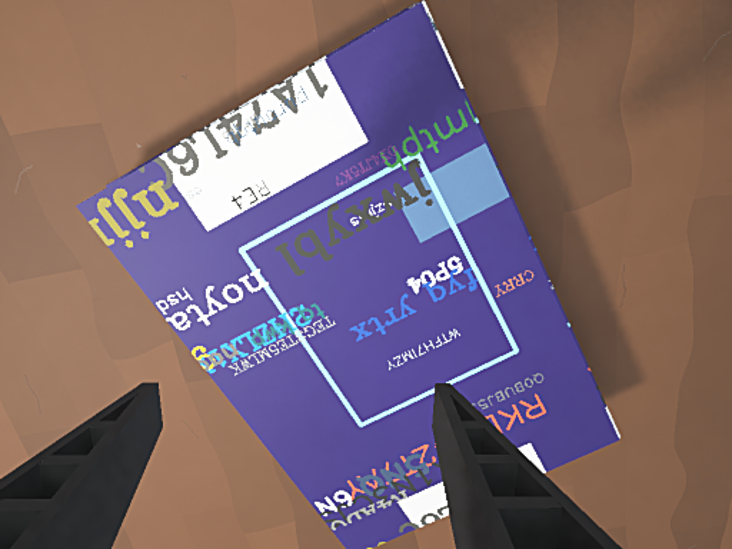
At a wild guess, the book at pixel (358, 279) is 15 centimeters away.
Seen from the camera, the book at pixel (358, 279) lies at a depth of 20 centimeters.
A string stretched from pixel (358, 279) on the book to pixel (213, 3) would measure 10 centimeters.
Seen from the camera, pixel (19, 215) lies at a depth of 21 centimeters.
